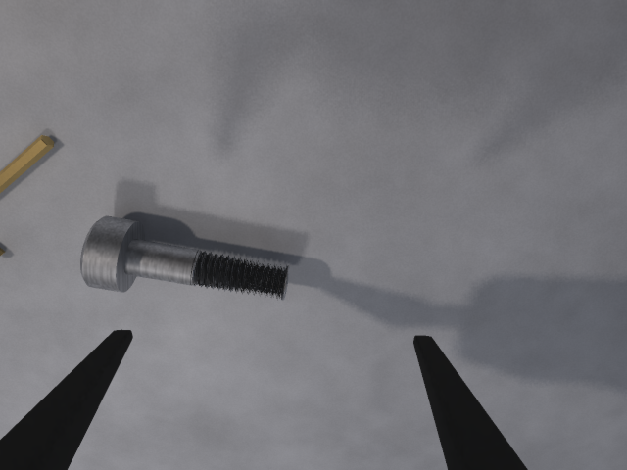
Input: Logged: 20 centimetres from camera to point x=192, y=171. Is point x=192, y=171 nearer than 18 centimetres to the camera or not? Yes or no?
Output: No
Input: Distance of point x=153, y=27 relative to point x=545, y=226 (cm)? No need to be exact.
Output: 22 centimetres
